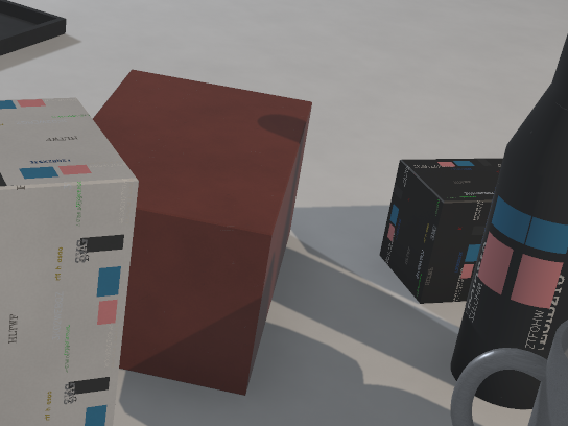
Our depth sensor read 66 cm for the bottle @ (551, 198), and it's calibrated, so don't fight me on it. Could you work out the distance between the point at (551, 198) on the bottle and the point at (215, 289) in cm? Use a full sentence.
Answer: In the real scene, the point at (551, 198) on the bottle and the point at (215, 289) are separated by 20 cm, point to point.
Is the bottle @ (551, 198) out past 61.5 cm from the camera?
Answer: yes
